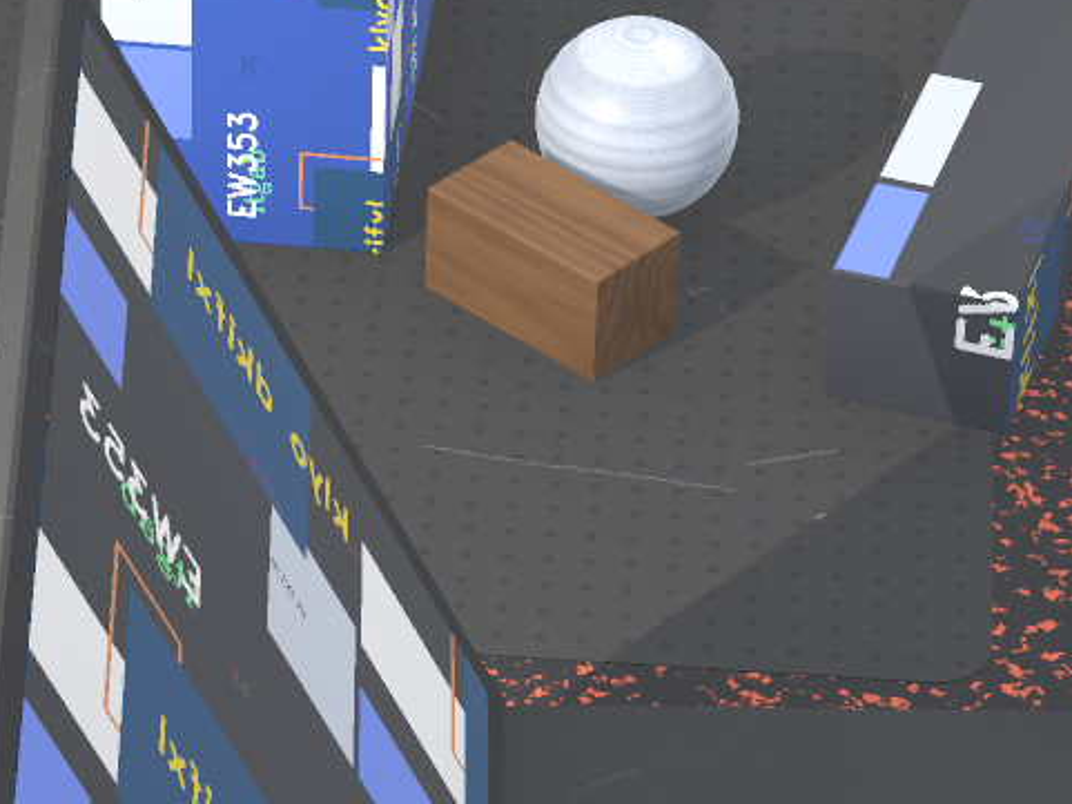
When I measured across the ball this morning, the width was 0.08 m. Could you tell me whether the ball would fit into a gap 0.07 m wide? No
